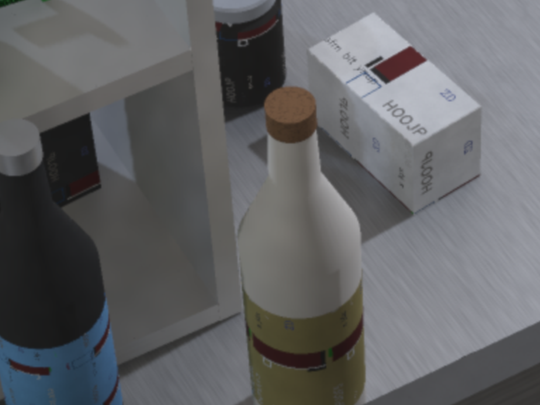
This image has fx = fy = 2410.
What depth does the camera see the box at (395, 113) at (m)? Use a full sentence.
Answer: The box at (395, 113) is at a depth of 1.708 m.
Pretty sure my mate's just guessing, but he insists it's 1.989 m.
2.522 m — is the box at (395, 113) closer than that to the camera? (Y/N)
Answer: Y
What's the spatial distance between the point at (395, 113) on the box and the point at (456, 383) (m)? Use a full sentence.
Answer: The segment joining the point at (395, 113) on the box and the point at (456, 383) has a length of 0.649 m.
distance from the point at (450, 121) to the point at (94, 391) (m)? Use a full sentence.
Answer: The 3D distance between the point at (450, 121) and the point at (94, 391) comes to 0.341 m.
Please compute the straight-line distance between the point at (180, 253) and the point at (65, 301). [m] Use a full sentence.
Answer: The distance from the point at (180, 253) to the point at (65, 301) is 0.254 m.
